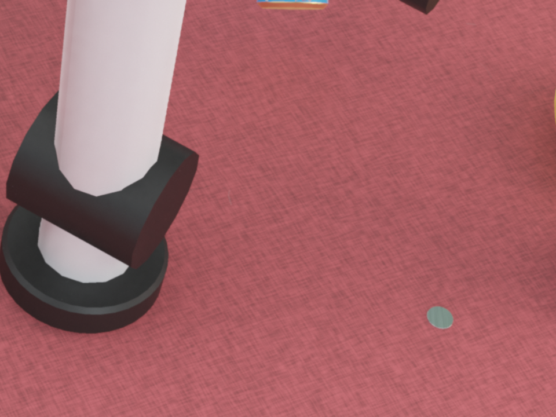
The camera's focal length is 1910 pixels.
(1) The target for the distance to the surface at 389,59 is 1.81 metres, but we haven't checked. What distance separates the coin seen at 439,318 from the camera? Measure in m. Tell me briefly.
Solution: Approximately 1.69 metres.
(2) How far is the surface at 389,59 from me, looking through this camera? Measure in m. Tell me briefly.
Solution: Roughly 1.89 metres from the viewpoint.
